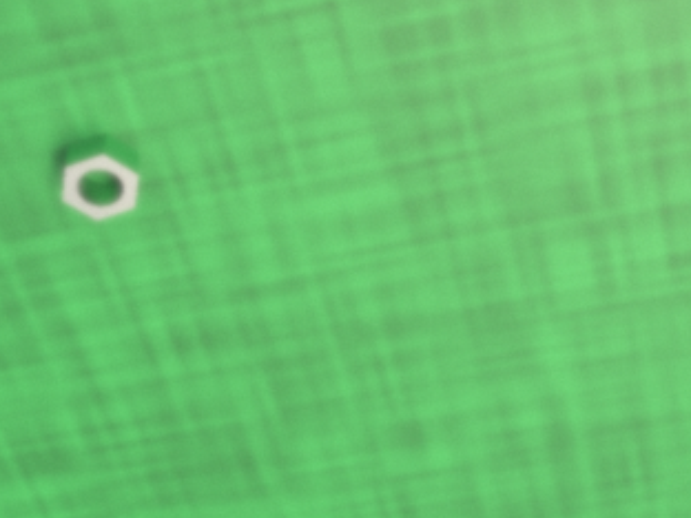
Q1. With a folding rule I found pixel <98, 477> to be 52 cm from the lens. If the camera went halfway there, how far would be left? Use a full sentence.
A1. That would be 26 cm.

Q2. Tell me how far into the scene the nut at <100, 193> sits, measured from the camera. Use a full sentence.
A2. The nut at <100, 193> sits 44.6 cm from the camera.

